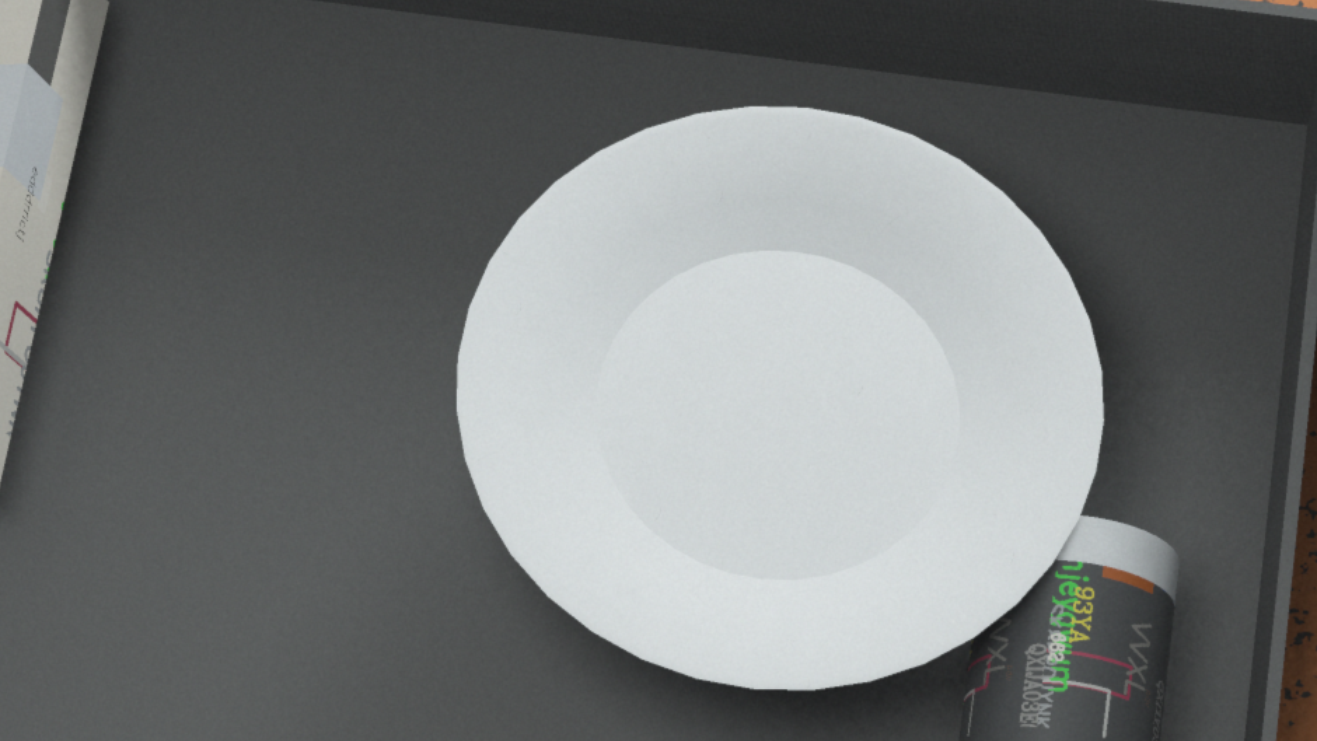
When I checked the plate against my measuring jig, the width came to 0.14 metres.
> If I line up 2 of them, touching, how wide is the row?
0.28 metres
